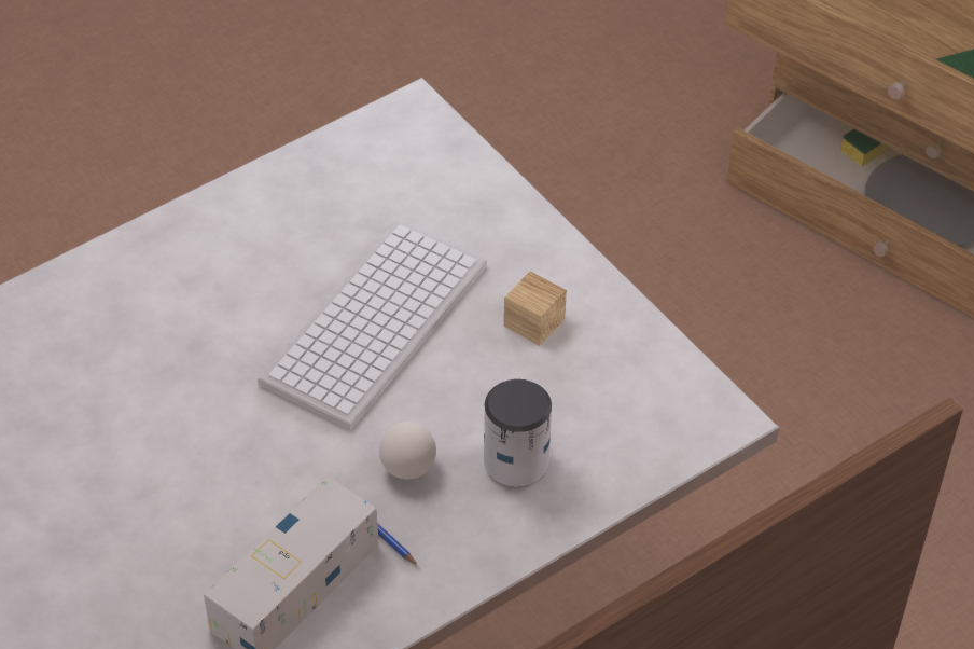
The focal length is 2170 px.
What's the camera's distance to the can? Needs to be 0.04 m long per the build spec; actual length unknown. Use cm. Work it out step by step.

Physical span ≈ 12.4 cm
Endpoints: (517, 380), (517, 486)
Apparent span = 486 - 380 = 106 px
Depth = focal length · physical span / apparent span = 2170 · 12.4 / 106 = 253.8 cm
